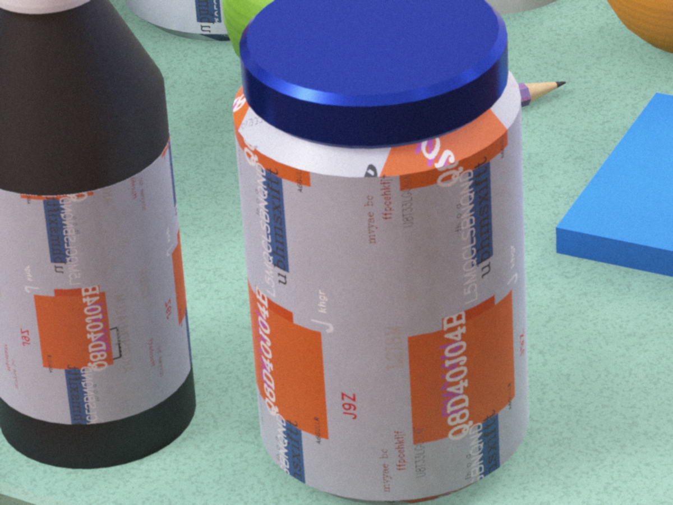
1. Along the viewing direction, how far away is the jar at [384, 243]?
73.2 cm
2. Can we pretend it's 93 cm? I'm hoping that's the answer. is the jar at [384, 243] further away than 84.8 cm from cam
No
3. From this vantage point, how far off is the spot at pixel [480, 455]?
77.6 cm
